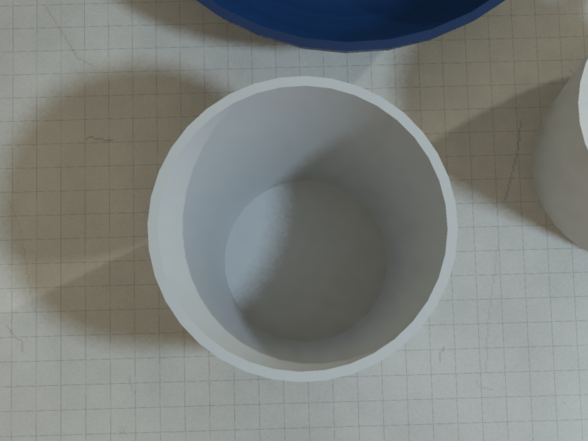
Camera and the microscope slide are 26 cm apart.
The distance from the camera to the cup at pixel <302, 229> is 42.3 cm.
